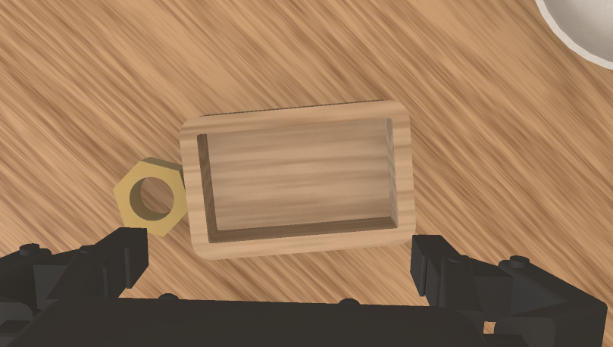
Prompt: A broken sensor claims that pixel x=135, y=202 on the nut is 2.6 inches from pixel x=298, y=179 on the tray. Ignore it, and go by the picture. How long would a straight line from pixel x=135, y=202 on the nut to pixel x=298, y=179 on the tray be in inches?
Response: 3.1 inches.

